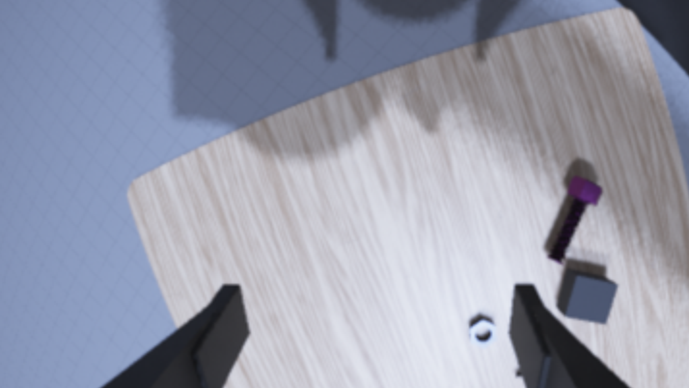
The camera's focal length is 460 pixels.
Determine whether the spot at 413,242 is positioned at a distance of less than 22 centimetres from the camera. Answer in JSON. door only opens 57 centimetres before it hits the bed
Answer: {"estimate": false}
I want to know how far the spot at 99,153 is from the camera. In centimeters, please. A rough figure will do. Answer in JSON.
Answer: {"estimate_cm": 30}
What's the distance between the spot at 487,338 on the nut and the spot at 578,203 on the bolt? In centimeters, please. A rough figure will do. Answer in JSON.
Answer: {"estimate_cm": 10}
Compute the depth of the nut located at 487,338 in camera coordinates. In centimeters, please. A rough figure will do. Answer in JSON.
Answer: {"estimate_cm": 26}
